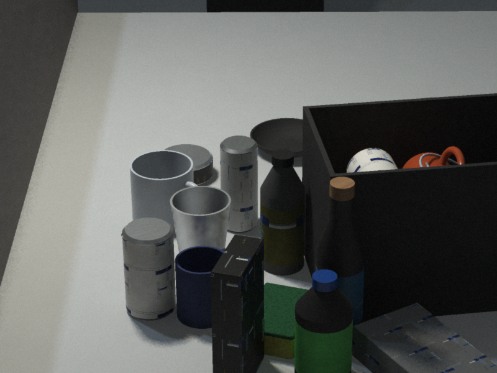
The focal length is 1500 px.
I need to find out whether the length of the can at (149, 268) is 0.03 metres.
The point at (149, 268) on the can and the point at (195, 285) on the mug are 0.06 metres apart.
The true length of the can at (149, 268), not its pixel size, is 0.13 metres.
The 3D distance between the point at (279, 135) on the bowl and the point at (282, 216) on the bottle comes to 0.42 metres.
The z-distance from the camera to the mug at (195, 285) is 1.91 metres.
